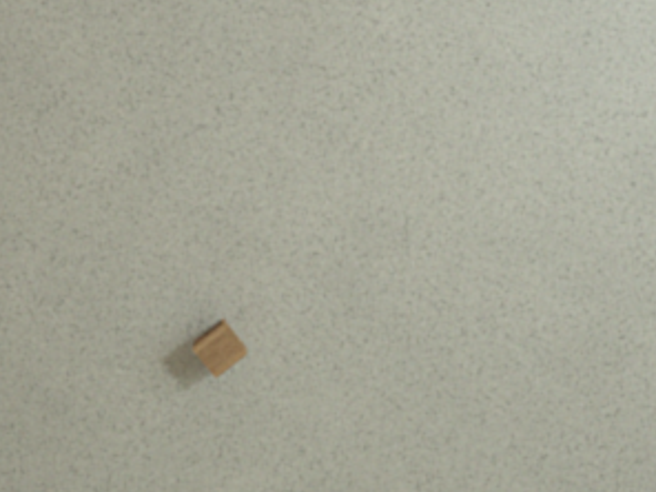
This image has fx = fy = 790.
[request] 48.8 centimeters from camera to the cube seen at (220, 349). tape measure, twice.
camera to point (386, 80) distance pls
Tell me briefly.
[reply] 51.1 centimeters from the camera.
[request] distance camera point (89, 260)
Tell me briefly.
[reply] 49.9 centimeters from the camera.
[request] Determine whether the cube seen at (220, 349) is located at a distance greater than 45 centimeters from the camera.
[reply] Yes
